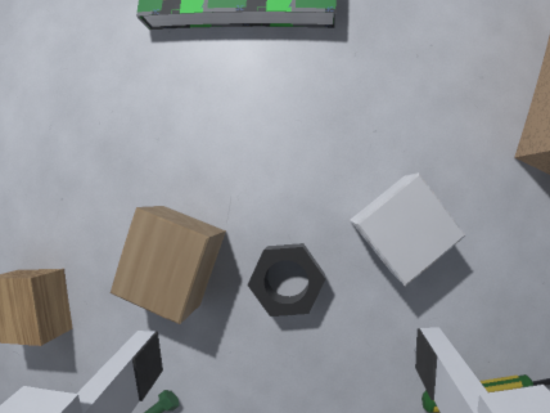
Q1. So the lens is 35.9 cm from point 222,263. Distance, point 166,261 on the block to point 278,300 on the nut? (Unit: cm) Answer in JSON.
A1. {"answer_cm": 8.9}

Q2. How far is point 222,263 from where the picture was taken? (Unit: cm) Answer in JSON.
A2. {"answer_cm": 35.9}

